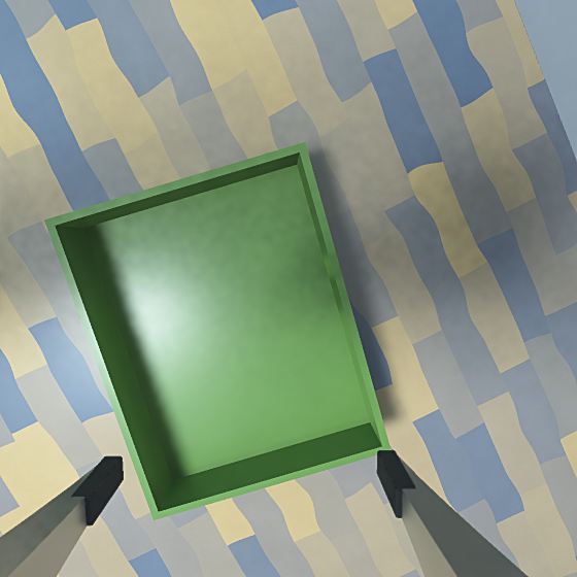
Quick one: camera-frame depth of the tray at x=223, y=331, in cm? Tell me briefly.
Around 26.2cm.
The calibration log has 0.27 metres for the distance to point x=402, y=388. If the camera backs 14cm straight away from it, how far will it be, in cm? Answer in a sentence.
It works out to 41cm.
